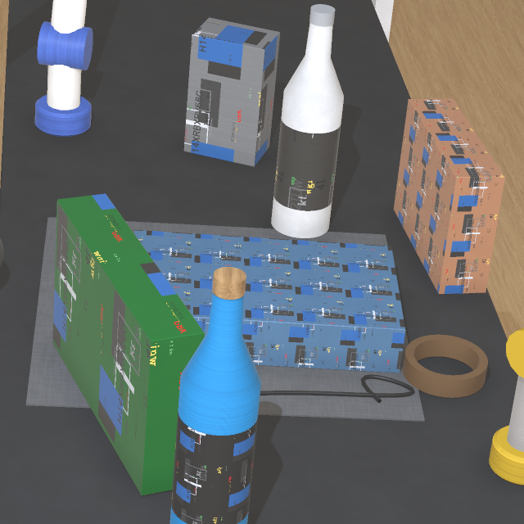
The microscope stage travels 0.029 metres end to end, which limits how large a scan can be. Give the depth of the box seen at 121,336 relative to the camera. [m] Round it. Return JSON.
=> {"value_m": 1.8}
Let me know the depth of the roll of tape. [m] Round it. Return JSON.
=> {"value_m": 2.1}
